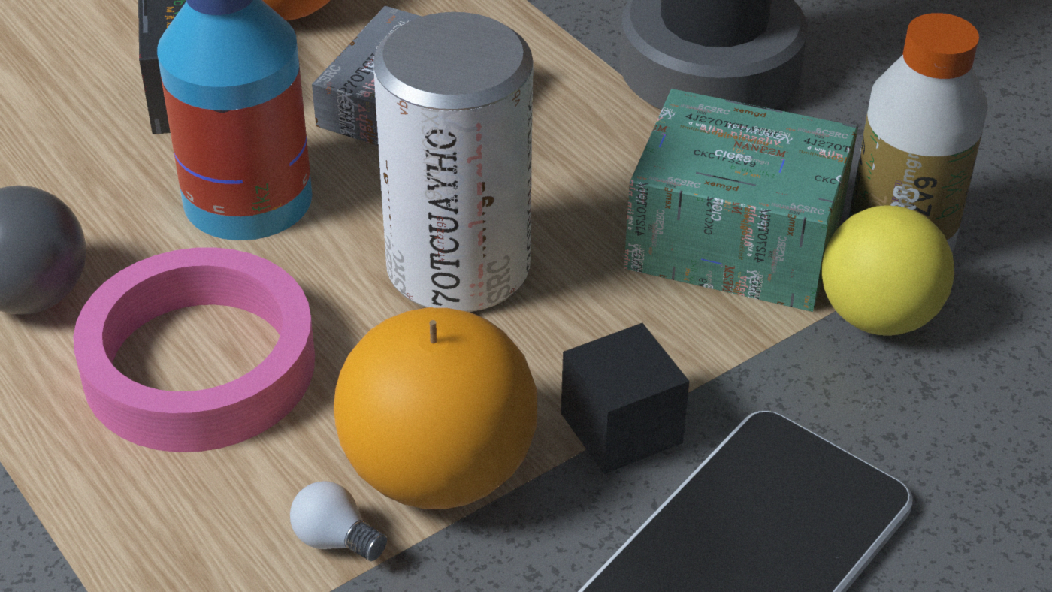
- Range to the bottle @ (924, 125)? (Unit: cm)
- About 75.1cm.
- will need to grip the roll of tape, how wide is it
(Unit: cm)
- About 9.8cm.
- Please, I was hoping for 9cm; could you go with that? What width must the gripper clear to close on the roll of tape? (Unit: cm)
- About 9.8cm.
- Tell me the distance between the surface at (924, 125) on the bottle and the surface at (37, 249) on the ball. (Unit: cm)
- About 38.3cm.
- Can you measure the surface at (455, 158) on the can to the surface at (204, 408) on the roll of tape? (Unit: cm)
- About 14.4cm.
